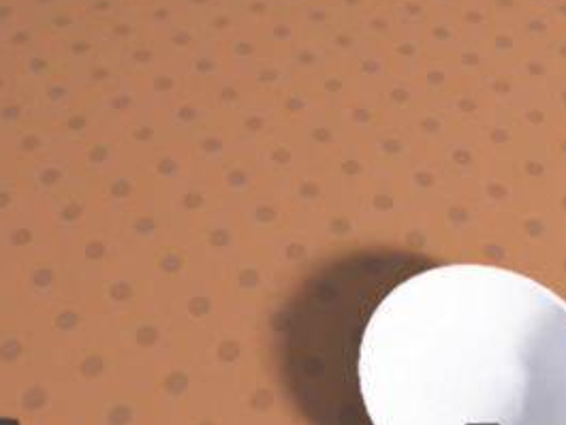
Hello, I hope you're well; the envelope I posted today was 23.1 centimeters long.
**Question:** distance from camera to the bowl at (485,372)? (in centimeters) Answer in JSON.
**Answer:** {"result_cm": 41.3}

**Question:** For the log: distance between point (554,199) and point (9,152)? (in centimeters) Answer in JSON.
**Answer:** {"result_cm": 36.9}

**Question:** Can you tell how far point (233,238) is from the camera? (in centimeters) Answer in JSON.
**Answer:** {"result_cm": 46.8}

